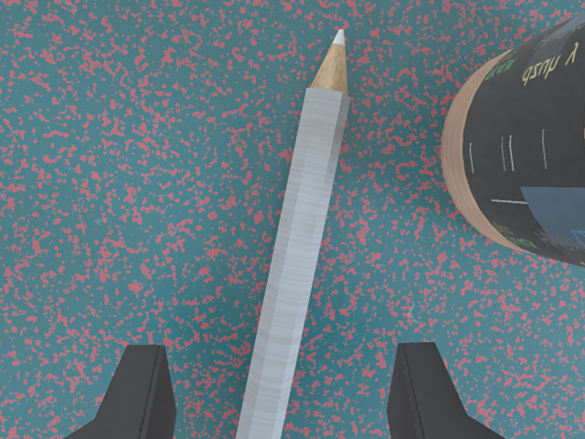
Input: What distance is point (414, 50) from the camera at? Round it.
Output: Somewhere near 6 in.
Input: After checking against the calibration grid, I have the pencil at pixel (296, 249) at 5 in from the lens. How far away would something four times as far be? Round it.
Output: That comes to 20 in.
